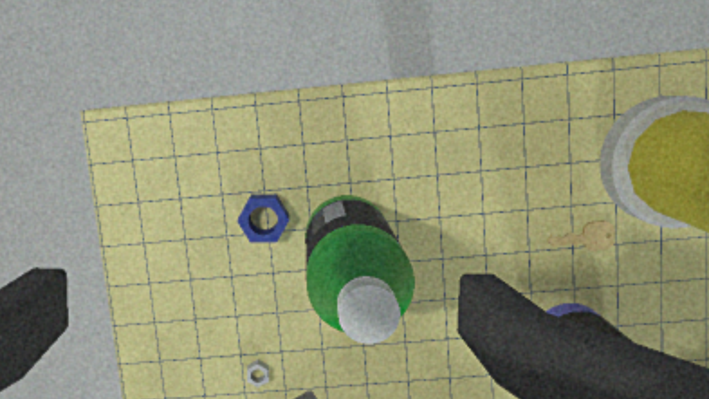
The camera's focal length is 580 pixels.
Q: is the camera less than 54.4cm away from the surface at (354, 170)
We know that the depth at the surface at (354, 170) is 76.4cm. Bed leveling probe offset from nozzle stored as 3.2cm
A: Nope.
